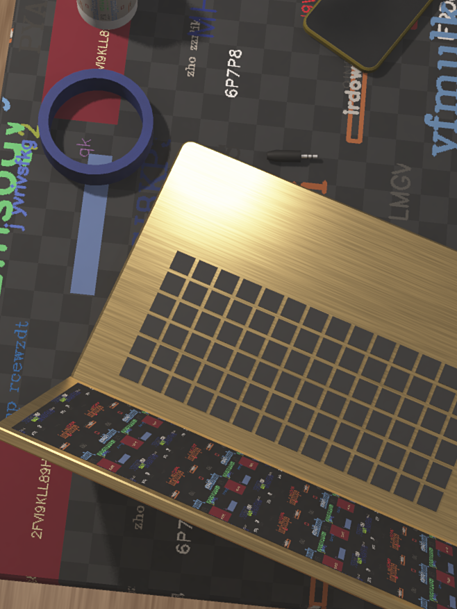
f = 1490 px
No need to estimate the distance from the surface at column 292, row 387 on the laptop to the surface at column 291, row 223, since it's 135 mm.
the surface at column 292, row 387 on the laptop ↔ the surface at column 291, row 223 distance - 135 mm
